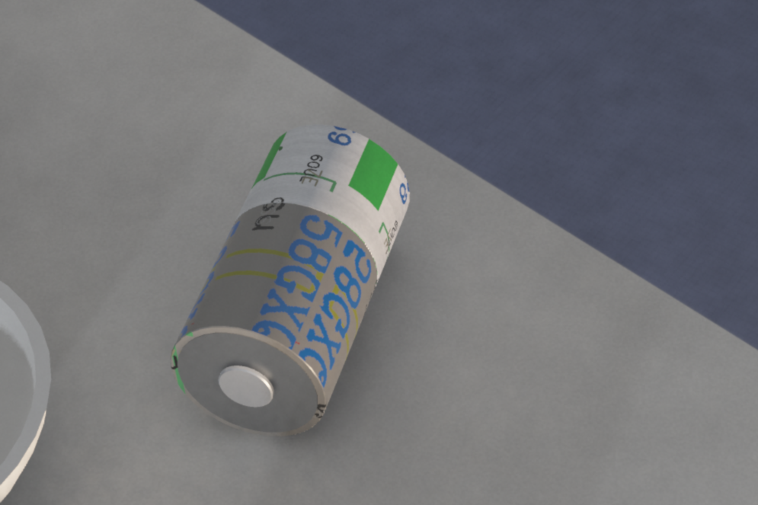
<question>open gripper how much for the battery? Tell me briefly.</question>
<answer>Roughly 32mm.</answer>
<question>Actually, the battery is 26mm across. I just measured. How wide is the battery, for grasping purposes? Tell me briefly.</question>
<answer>26mm</answer>
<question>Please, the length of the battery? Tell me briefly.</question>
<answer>55mm end to end.</answer>
